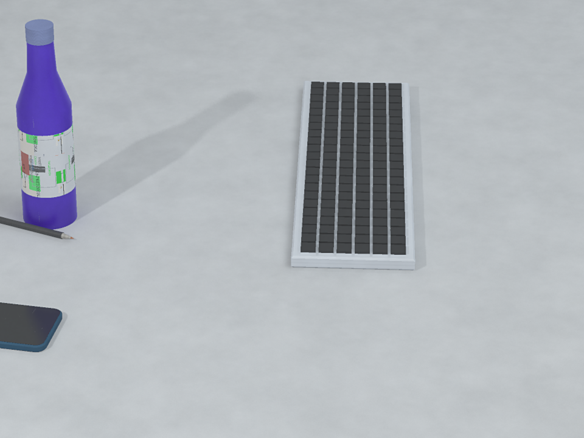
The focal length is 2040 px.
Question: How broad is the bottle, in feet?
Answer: 0.2

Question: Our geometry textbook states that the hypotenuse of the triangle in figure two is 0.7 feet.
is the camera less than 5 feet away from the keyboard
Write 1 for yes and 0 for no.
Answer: 0

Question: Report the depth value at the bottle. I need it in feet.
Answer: 7.1

